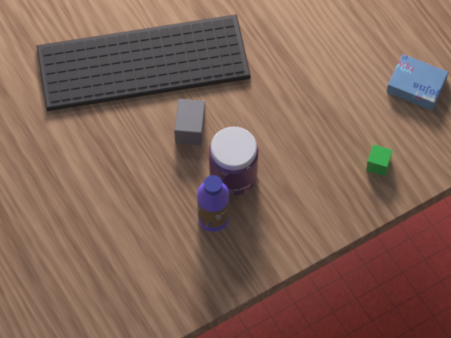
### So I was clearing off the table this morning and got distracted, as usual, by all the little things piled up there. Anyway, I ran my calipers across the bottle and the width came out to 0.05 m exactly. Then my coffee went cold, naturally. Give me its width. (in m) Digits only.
0.05

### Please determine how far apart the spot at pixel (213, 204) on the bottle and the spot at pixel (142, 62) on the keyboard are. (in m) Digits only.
0.34

